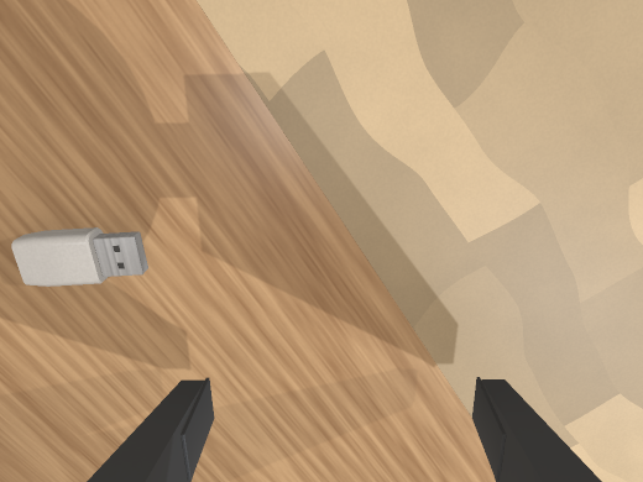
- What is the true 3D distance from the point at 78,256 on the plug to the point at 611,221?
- Around 15.4cm.
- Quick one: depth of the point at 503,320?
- Around 14.3cm.
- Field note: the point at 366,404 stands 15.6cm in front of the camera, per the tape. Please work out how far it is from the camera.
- 15.6cm.
